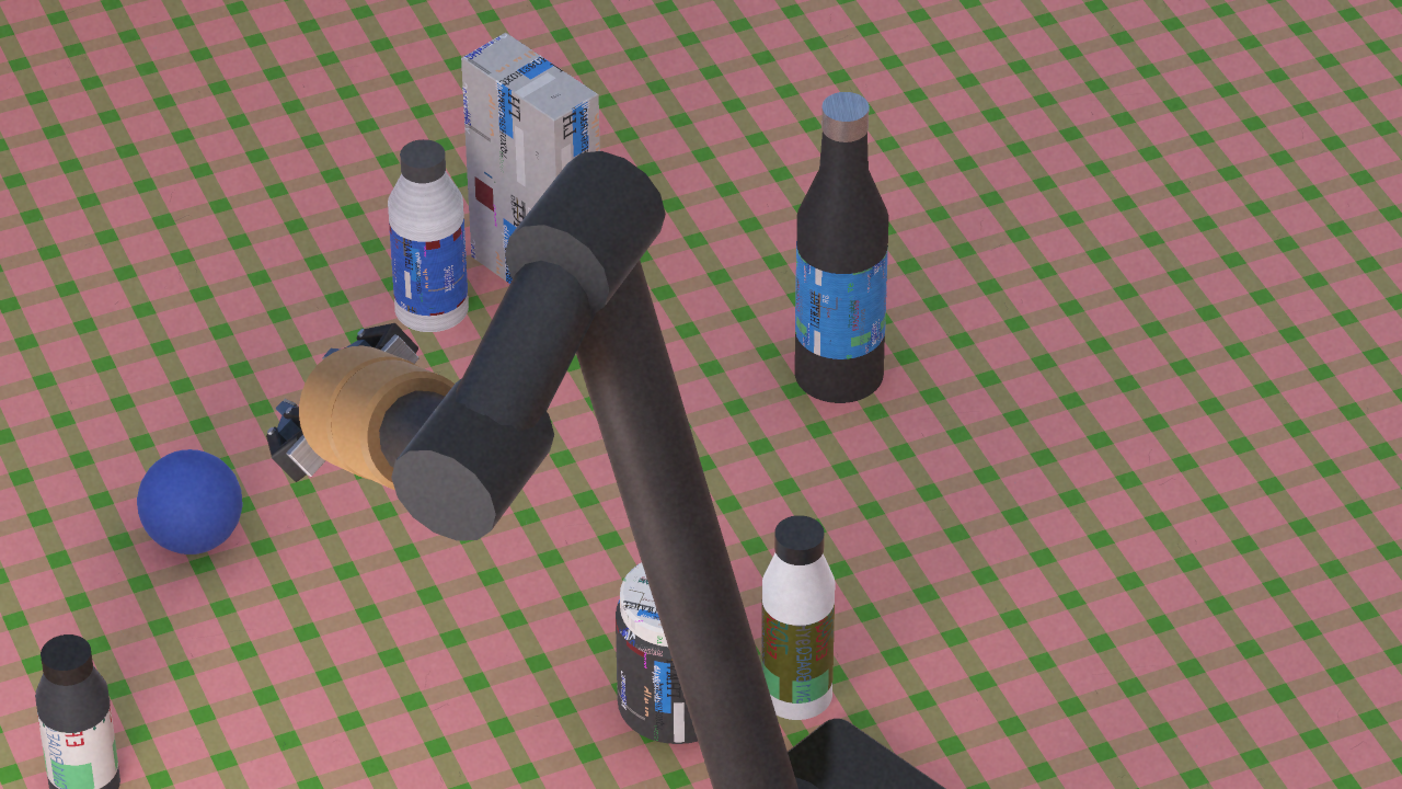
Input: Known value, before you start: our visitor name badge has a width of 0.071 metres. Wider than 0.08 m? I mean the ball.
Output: no
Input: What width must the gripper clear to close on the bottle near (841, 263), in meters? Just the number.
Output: 0.06
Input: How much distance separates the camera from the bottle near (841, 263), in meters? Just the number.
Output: 2.91
